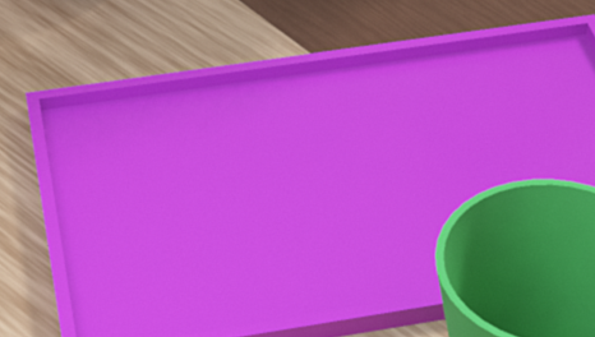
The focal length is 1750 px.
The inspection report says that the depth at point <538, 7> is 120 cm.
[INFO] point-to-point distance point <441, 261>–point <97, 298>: 22.3 cm
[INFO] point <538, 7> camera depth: 120 cm
